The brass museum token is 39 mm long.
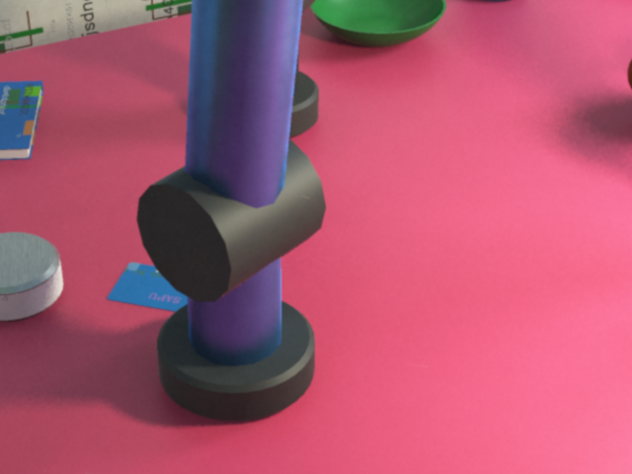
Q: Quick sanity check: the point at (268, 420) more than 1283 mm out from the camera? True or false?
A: false
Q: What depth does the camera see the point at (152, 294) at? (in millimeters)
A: 1104
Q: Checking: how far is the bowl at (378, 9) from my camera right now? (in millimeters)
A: 1538
